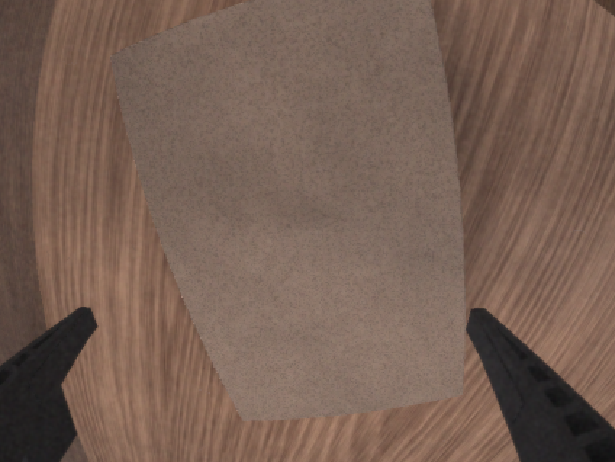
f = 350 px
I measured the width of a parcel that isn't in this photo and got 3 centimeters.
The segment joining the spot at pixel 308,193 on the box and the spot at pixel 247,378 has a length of 11 centimeters.
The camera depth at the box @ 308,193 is 14 centimeters.
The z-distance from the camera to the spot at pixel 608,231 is 16 centimeters.
